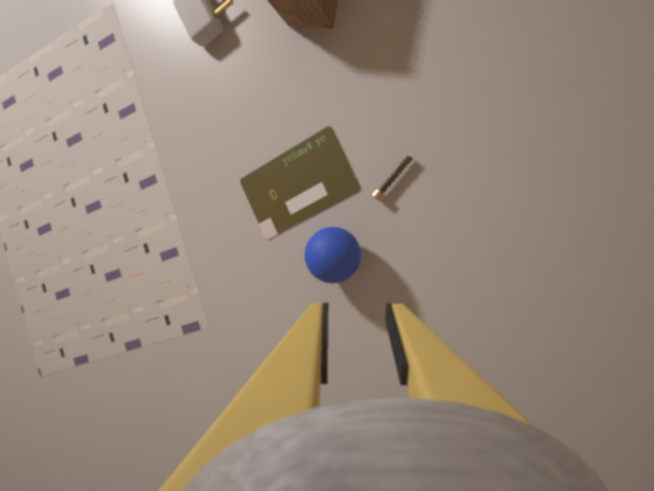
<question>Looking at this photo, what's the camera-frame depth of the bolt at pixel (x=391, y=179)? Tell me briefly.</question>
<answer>Roughly 0.274 m.</answer>
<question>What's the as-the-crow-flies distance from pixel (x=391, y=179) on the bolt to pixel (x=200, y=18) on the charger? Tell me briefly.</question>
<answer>Looks like 0.193 m.</answer>
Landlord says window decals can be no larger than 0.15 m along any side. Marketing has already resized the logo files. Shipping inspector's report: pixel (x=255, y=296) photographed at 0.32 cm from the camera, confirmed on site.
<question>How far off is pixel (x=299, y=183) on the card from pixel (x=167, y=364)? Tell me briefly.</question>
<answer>They're about 0.2 m apart.</answer>
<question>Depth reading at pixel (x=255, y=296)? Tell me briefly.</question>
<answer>0.32 cm can't be right. It looks like about 0.318 m.</answer>
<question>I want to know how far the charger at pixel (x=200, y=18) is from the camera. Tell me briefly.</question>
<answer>Roughly 0.302 m.</answer>
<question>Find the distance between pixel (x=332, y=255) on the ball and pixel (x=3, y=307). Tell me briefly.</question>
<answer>Looks like 0.376 m.</answer>
